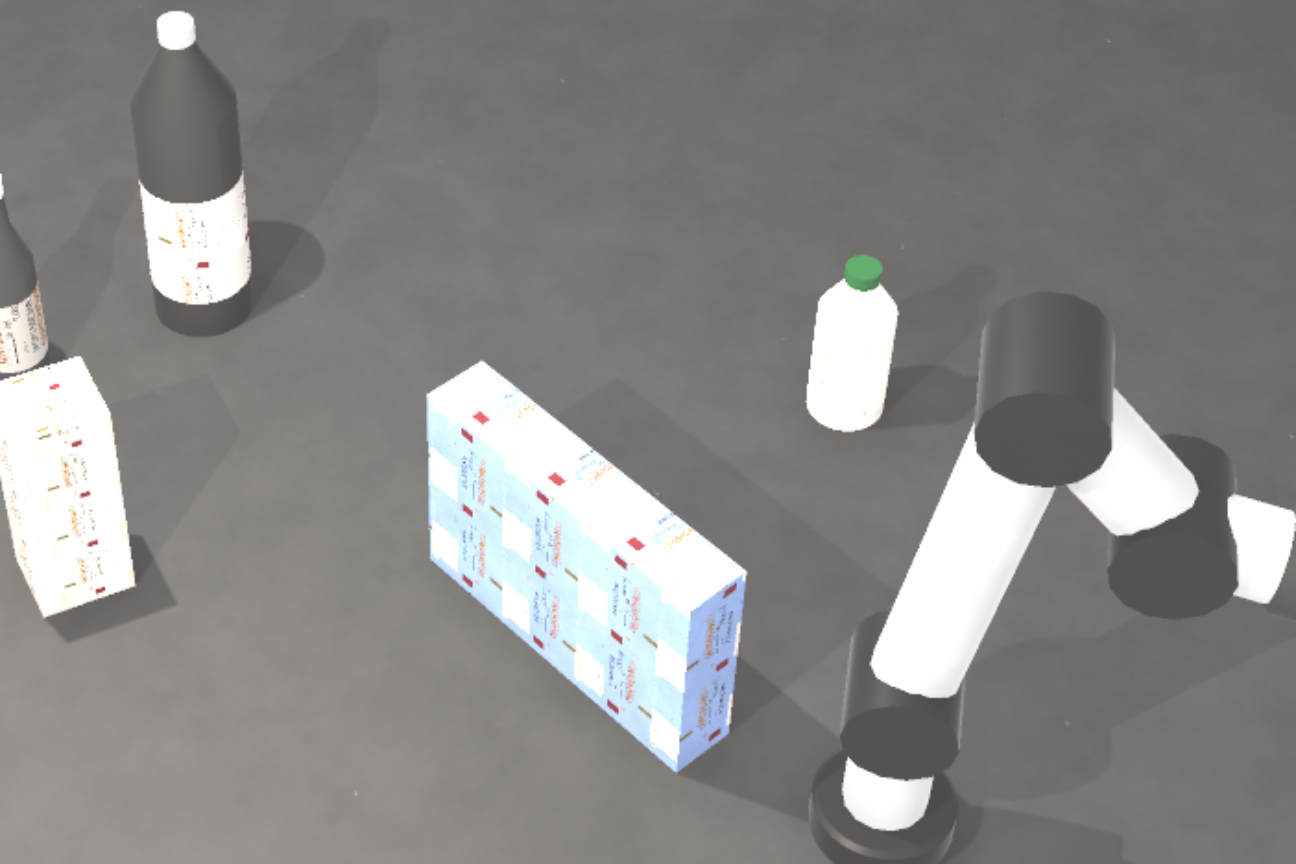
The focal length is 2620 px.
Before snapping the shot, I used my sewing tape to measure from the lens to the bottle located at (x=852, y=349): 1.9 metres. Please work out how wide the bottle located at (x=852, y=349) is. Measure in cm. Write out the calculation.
Distance from the camera = 190.0 cm (from the question)
Endpoints: (815, 337), (892, 348)
Apparent size = sqrt((892 - 815)^2 + (348 - 337)^2) = 78 px
True size = distance from the camera * apparent size / focal length = 190.0 * 78 / 2620 = 5.7 cm
